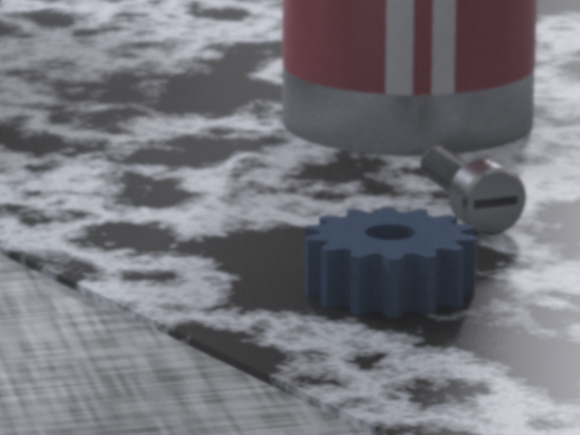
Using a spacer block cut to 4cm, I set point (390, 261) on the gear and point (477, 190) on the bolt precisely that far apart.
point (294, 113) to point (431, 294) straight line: 10cm
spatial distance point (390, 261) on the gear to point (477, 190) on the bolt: 4cm
